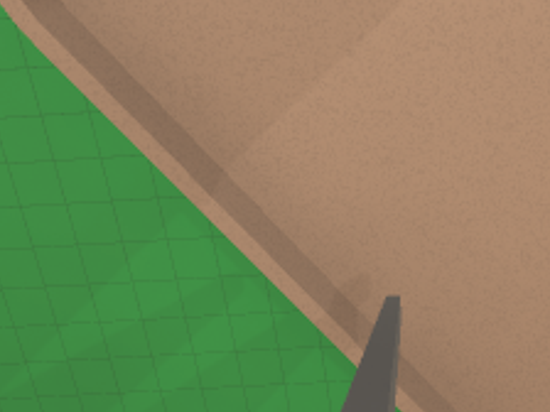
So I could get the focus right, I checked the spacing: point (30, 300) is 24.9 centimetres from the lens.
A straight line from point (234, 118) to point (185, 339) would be 8.1 centimetres long.
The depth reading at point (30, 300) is 24.9 centimetres.
